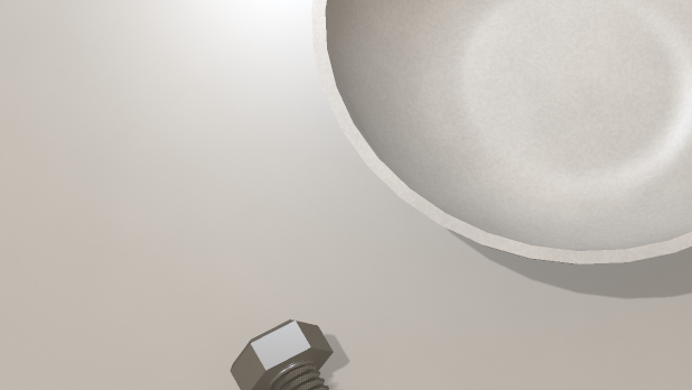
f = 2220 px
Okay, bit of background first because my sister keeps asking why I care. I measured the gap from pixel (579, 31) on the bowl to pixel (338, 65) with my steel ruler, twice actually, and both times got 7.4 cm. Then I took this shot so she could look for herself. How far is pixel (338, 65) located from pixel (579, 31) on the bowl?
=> 7.4 cm
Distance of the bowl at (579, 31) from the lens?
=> 60.2 cm
